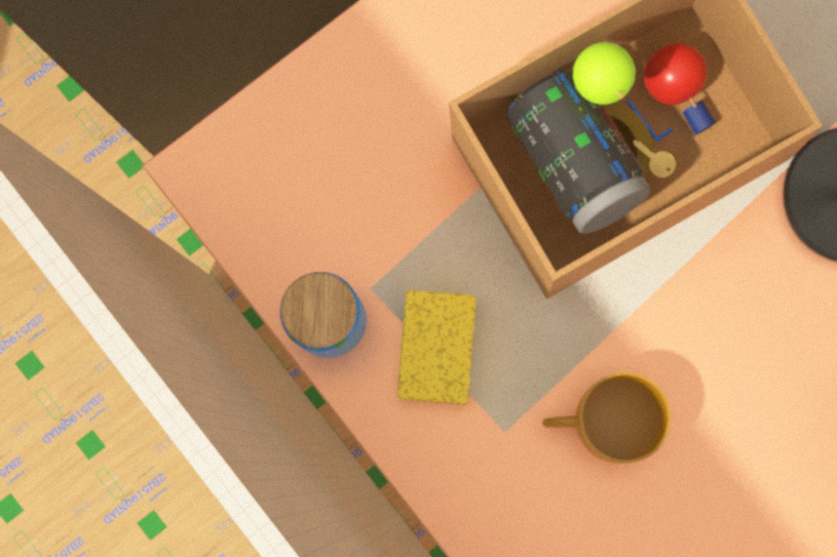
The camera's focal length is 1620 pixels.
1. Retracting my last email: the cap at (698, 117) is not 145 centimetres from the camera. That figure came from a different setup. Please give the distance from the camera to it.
171 centimetres
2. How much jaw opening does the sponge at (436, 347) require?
7 centimetres
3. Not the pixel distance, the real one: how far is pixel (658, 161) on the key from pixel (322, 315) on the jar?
38 centimetres
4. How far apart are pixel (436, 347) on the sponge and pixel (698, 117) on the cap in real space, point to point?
37 centimetres
